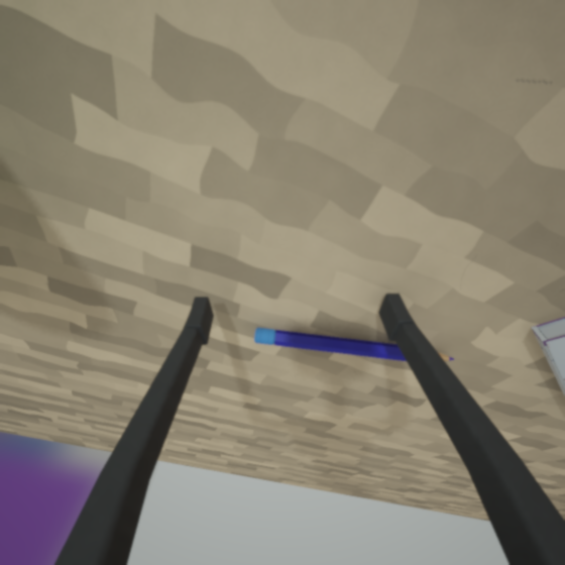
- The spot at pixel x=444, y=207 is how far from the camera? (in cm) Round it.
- about 10 cm
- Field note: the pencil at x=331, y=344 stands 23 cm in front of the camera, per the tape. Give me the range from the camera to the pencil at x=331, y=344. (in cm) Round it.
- 23 cm
